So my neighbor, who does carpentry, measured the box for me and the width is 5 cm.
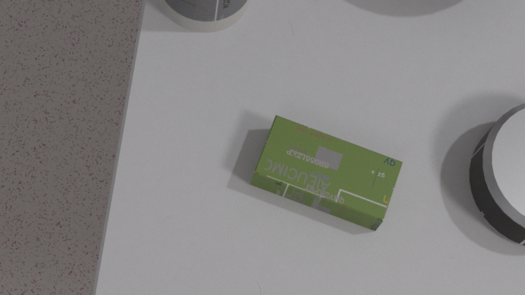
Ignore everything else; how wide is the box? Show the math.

Real size ≈ 5.0 cm (given)
There's nothing to calculate: the width is 5.0 cm.
